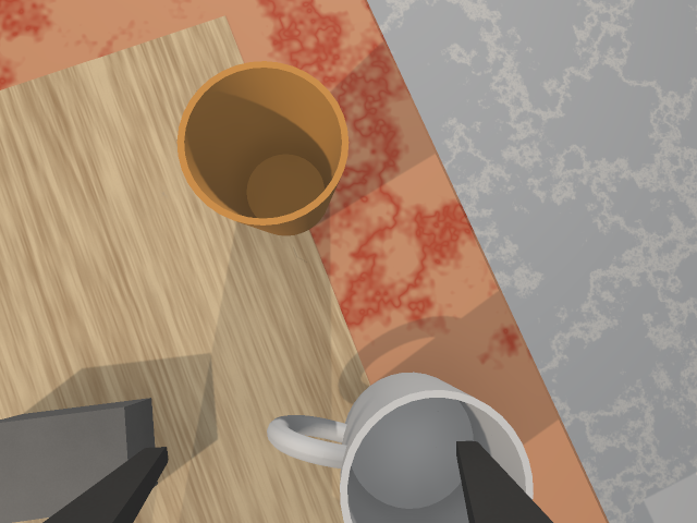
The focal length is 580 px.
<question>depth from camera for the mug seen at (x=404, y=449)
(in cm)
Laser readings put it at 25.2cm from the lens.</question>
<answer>From what you told me, 25.2cm.</answer>
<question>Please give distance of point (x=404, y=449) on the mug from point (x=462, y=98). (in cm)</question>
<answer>85.7cm</answer>
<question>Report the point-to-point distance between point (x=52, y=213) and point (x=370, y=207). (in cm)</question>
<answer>14.2cm</answer>
